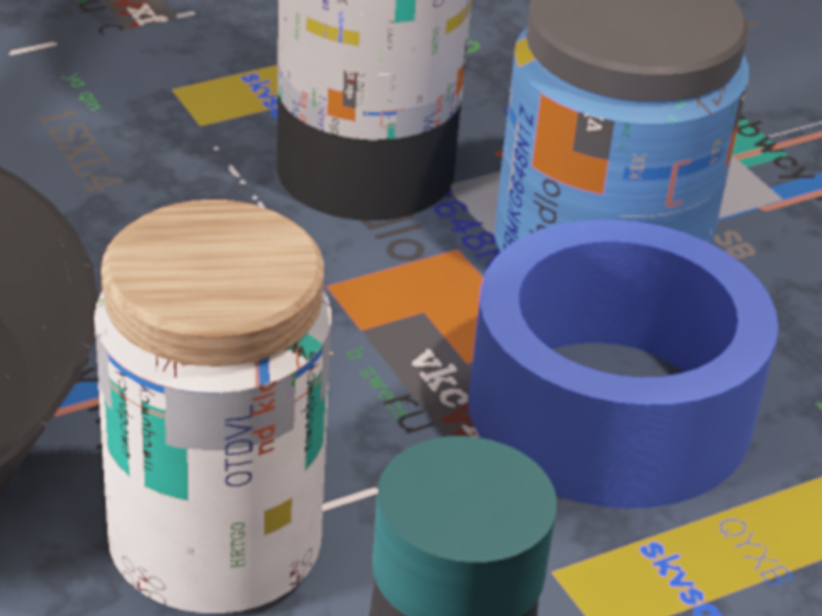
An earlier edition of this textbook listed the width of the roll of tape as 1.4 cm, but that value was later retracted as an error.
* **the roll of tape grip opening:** 9.9 cm
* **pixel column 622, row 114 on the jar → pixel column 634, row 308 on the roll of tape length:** 7.5 cm
